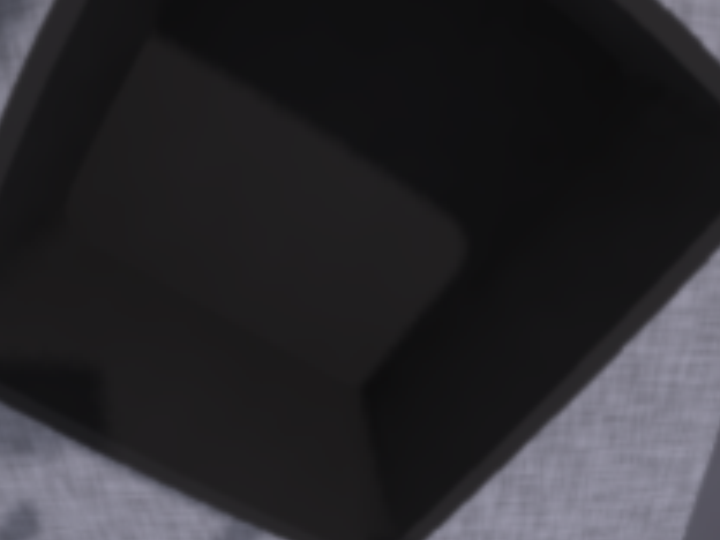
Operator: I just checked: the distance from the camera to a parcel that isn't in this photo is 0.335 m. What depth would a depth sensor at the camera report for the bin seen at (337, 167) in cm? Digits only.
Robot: 21.9
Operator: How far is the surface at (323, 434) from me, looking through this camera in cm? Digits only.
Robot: 22
